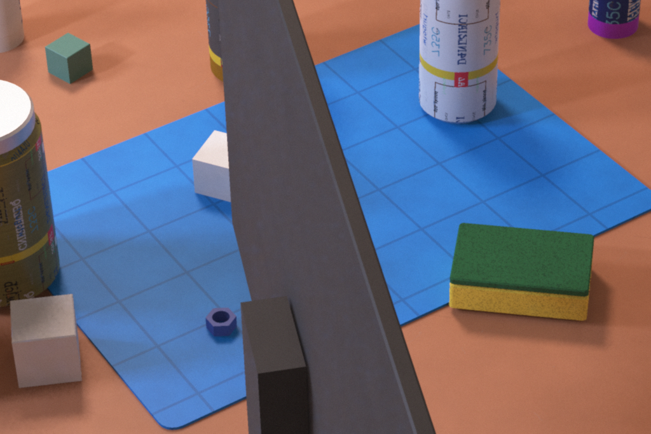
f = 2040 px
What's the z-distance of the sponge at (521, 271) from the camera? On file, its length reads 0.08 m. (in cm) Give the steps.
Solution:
Actual size = 8.0 cm (from the question)
Edges: (452, 264), (590, 277)
Size in the image = √((590 - 452)² + (277 - 264)²) = 139 px
Distance from the camera = focal length × actual size / size in the image = 2040 × 8.0 / 139 = 117.4 cm
